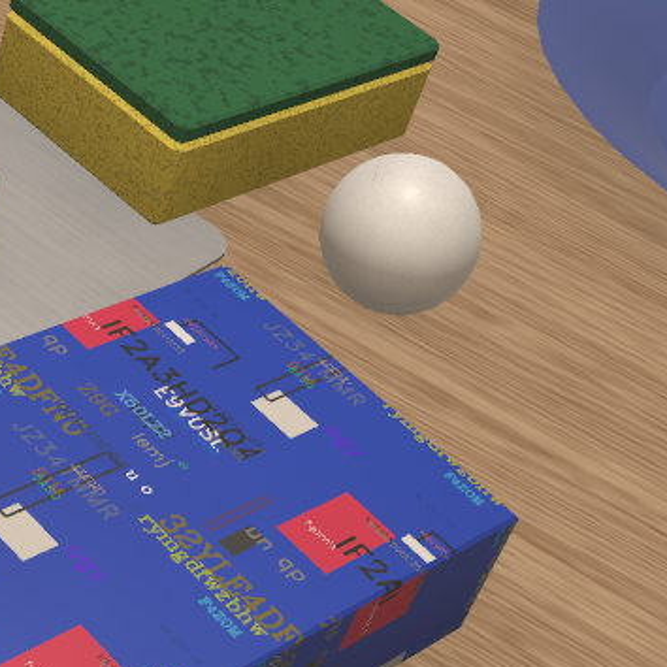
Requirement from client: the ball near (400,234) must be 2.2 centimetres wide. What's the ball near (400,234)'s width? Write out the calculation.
Distance from the camera ≈ 48.2 cm
Edge pixels: (321, 233), (481, 233)
Apparent span = 481 - 321 = 160 px
Focal length ≈ 1850 px
Real span = distance from the camera · apparent span / focal length = 48.2 · 160 / 1850 = 4.2 cm
